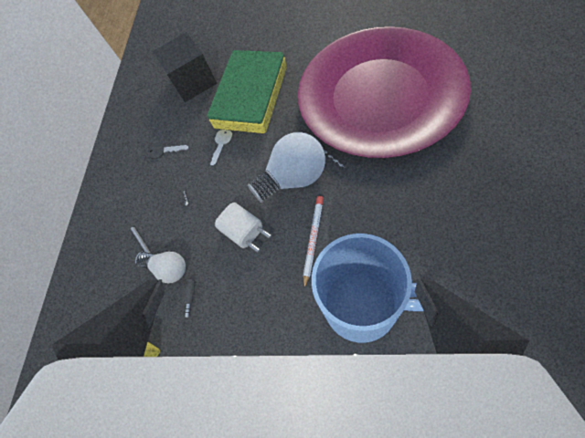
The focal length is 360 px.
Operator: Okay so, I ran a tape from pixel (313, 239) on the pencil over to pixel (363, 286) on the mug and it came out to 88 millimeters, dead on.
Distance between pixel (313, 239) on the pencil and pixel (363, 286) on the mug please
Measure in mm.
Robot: 88 millimeters
